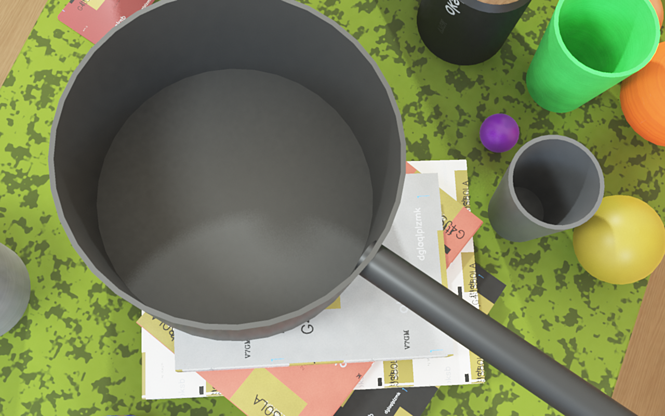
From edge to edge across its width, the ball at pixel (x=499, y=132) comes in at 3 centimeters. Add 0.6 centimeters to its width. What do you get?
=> 3.6 centimeters
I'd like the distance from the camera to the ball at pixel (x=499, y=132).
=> 68.6 centimeters
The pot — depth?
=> 61.5 centimeters
